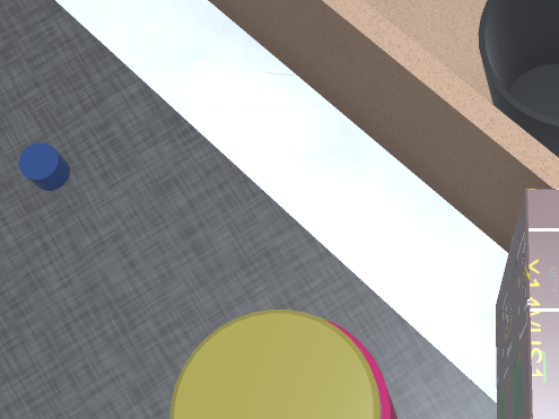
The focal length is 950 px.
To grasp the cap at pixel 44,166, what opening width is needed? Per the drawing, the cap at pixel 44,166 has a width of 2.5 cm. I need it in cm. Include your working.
Physical size = 2.5 cm (your figure)
No estimate is needed, so the answer is 2.5 cm.
